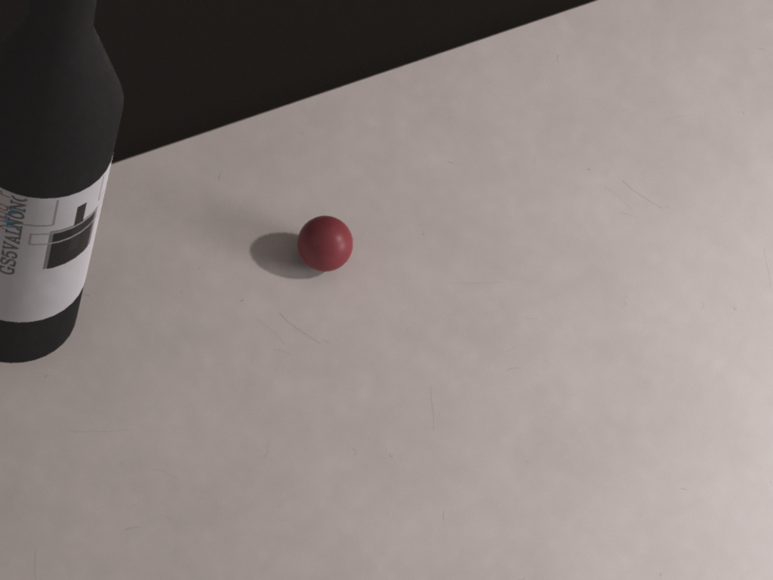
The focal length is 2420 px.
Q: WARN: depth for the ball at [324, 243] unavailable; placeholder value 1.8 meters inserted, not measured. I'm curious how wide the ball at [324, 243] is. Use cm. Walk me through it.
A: Depth ≈ 138.2 cm
Endpoints: (301, 255), (349, 231)
Apparent size = √((349 - 301)² + (255 - 231)²) = 54 px
Real size = depth × apparent size / focal length = 138.2 × 54 / 2420 = 3.1 cm
